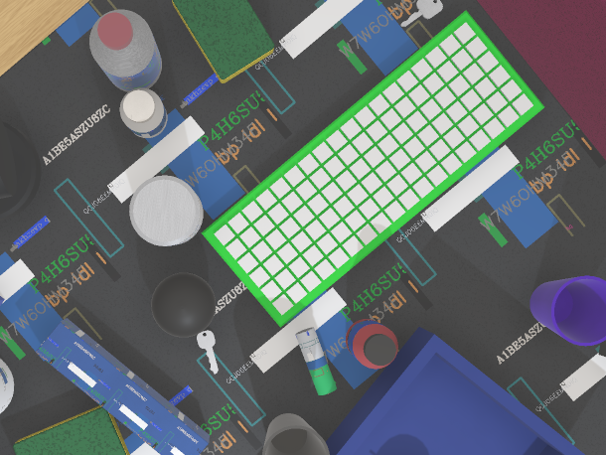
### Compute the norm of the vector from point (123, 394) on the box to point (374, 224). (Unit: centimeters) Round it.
approx. 31 cm

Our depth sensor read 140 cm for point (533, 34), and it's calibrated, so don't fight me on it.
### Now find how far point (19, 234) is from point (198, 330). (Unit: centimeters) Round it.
approx. 23 cm

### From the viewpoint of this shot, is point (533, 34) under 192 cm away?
yes

